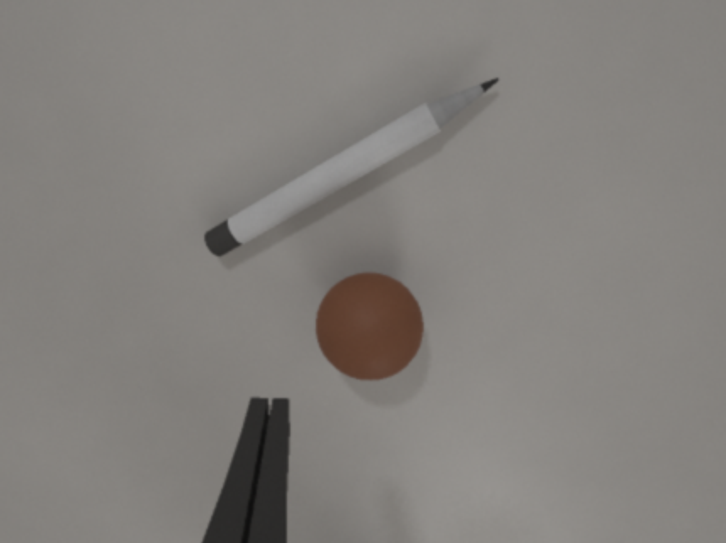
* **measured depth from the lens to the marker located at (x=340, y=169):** 220 mm
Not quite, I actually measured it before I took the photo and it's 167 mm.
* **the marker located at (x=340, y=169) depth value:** 167 mm
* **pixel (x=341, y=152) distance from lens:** 169 mm
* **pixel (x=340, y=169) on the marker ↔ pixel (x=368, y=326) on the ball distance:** 44 mm
